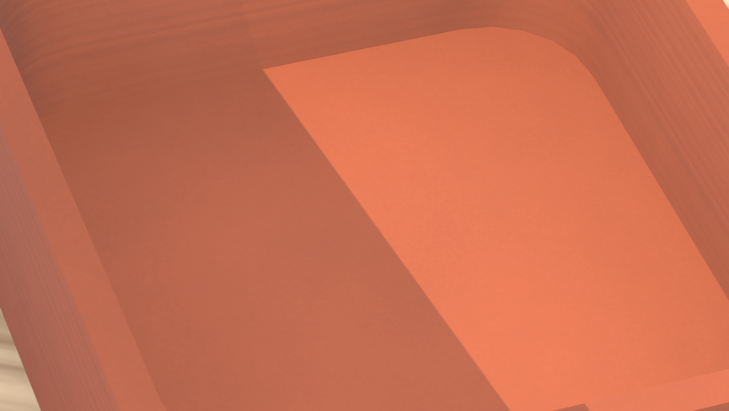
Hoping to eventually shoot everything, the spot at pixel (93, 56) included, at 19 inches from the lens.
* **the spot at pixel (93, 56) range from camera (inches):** 23.4
